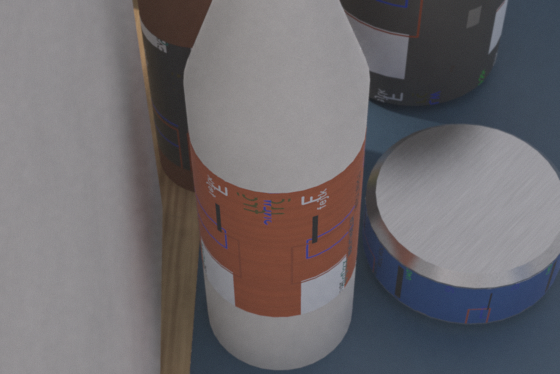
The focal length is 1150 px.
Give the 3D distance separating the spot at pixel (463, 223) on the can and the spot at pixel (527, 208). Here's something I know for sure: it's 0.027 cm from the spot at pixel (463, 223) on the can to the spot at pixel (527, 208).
That 0.027 cm doesn't fit this picture. I'd estimate 0.027 metres.

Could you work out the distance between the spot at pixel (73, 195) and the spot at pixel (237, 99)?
About 0.1 metres.

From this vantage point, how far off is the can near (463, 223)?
Maybe 0.46 metres.

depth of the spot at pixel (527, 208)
Roughly 0.465 metres.

